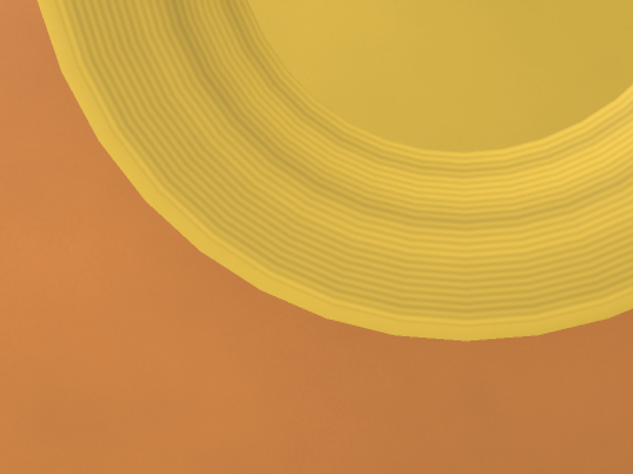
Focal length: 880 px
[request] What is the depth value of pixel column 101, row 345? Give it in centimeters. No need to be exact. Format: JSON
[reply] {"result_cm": 21}
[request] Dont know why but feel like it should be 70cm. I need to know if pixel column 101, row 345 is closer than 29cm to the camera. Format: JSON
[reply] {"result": true}
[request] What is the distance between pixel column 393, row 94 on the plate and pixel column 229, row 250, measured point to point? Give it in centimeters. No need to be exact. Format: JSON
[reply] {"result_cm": 5}
